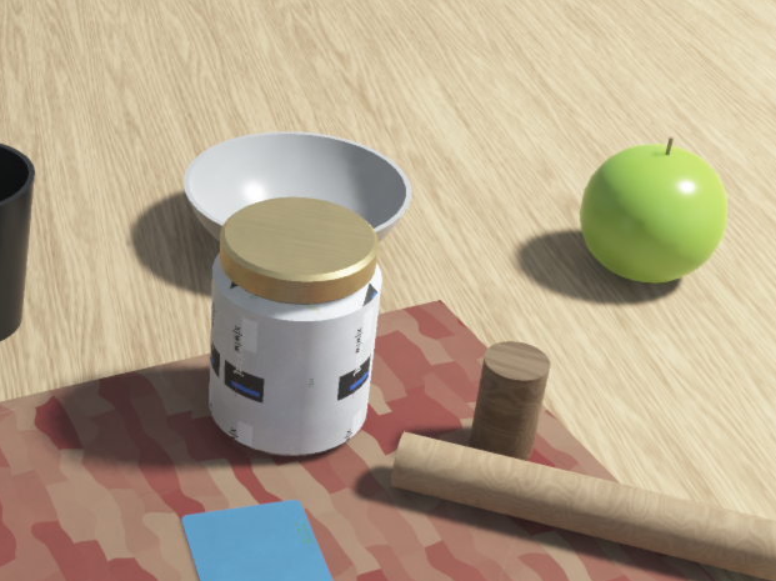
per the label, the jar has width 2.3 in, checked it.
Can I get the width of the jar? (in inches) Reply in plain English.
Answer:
It's 2.3 in.
